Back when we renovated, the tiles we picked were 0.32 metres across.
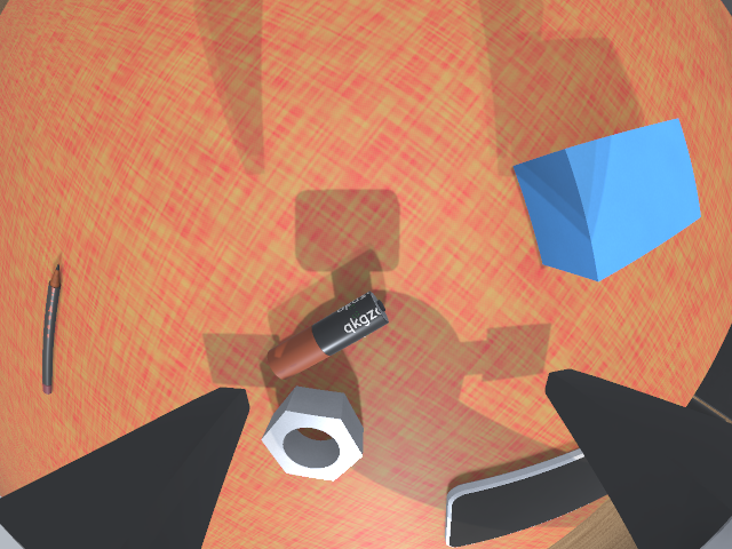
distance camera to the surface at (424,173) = 0.115 metres
